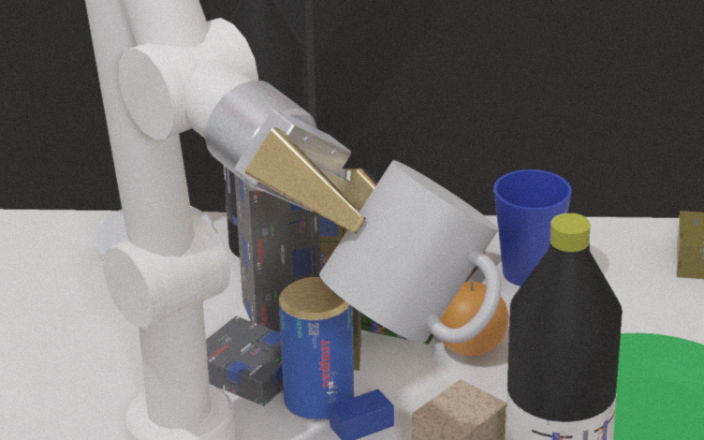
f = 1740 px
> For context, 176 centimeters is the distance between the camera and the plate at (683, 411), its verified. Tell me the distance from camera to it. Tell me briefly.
176 centimeters.
